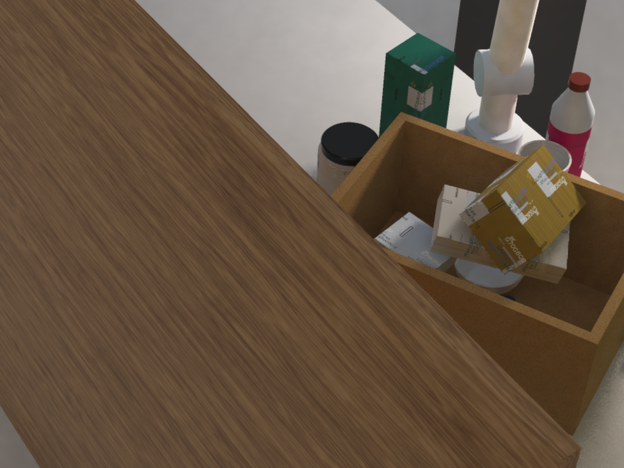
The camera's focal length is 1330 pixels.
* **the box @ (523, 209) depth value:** 5.3 feet
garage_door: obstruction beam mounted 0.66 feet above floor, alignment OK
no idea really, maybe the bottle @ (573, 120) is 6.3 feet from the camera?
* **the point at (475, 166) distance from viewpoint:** 5.8 feet
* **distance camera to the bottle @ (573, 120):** 6.1 feet
